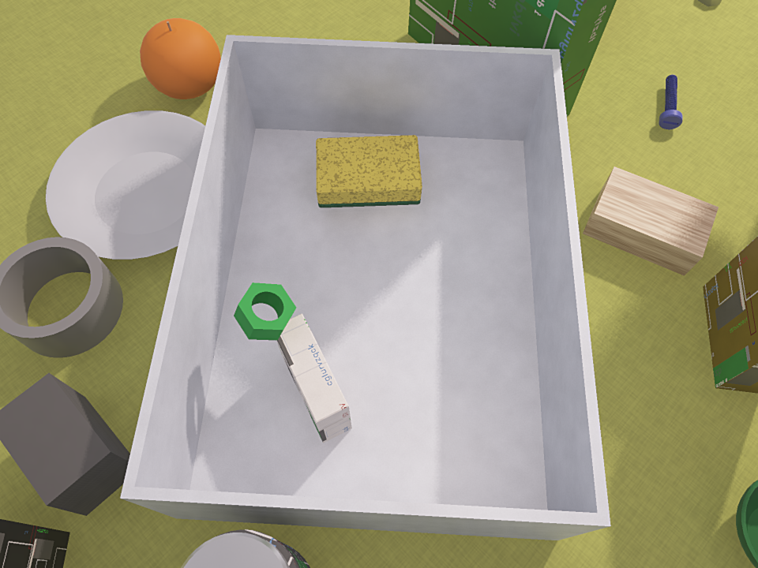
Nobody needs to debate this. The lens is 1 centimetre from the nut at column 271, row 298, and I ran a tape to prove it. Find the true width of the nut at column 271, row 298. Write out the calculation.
1 centimetre can't be right, so I'll go by the picture.
Distance from the camera ~ 45.9 cm
Opposite edges: (241, 298), (286, 324)
Size in the image = sqrt((286 - 241)**2 + (324 - 298)**2) = 52 px
Focal length ~ 610 px
True size = distance from the camera * size in the image / focal length = 45.9 * 52 / 610 = 3.9 cm
